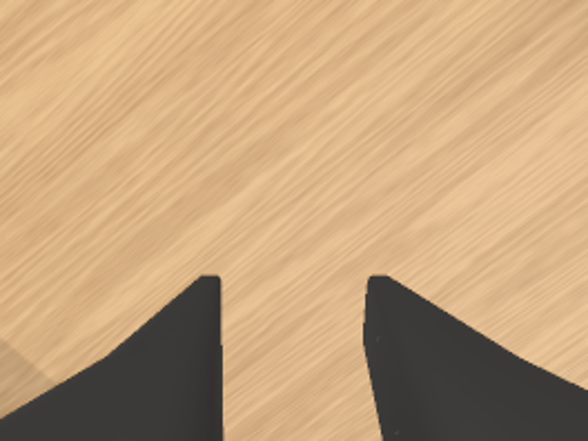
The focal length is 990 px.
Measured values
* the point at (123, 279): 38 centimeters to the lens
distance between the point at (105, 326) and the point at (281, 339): 7 centimeters
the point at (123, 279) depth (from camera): 38 centimeters
